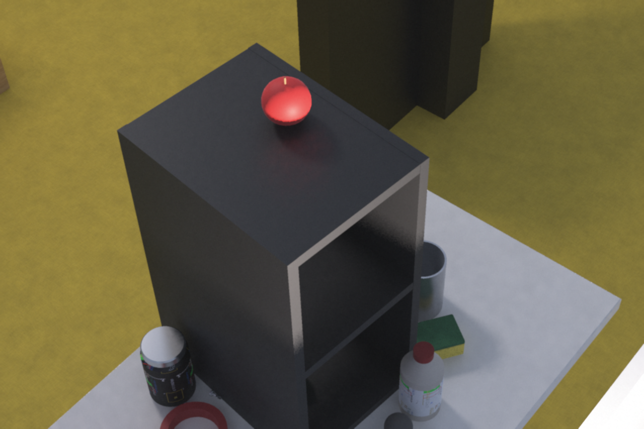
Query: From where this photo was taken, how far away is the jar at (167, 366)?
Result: 5.2 feet.
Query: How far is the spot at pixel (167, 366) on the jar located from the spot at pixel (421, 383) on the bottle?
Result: 1.2 feet.
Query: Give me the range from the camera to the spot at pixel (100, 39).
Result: 10.9 feet.
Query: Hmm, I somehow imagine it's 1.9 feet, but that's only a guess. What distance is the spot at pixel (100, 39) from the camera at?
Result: 10.9 feet.
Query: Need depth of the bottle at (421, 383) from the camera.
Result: 5.2 feet.
